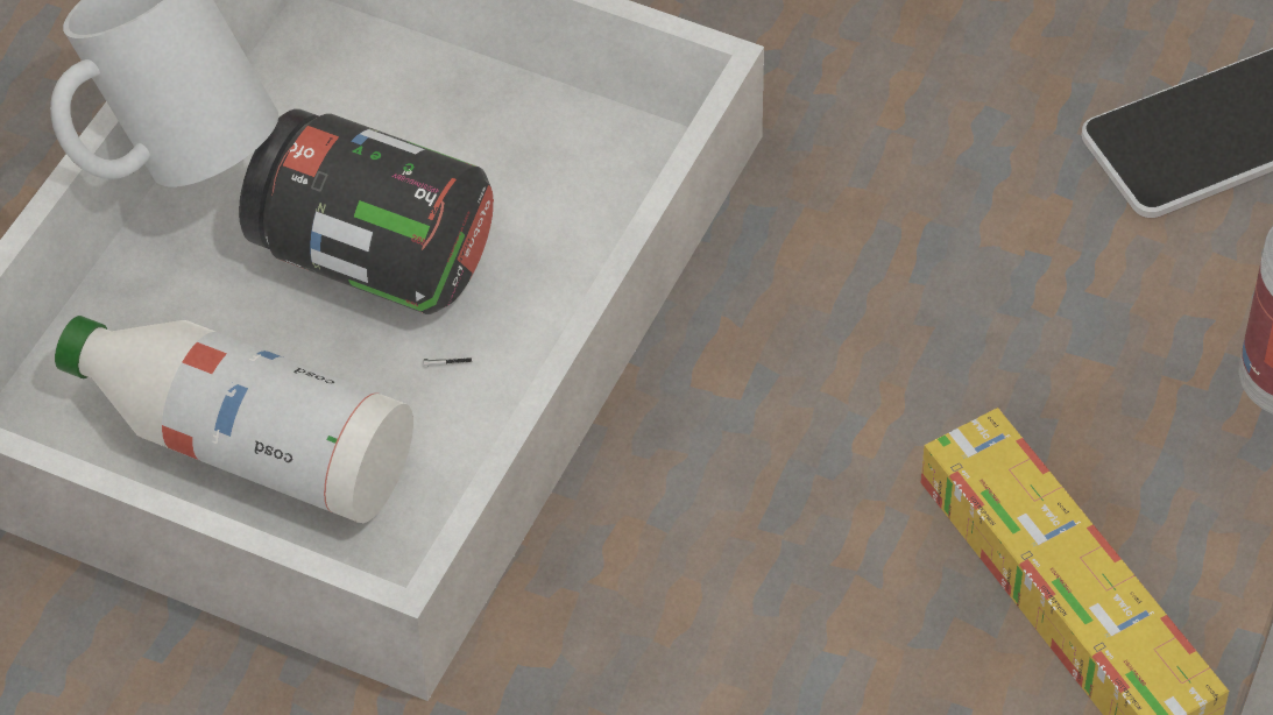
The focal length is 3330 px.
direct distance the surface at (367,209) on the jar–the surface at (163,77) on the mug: 12 cm
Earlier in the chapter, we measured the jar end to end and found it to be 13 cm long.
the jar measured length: 13 cm
